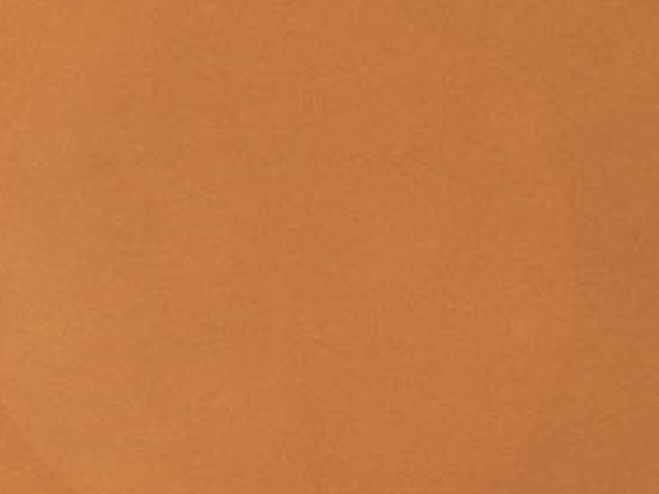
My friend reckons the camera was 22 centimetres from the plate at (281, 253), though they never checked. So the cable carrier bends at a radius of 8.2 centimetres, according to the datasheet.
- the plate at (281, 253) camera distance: 18.6 centimetres
